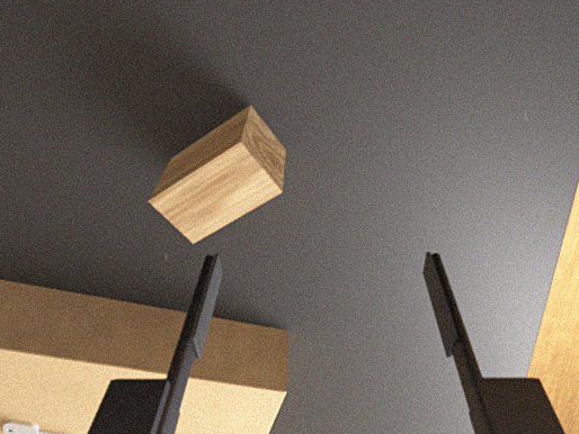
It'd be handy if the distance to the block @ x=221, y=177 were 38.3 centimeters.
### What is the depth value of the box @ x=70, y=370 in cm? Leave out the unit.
27.5

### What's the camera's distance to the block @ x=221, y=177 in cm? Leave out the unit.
20

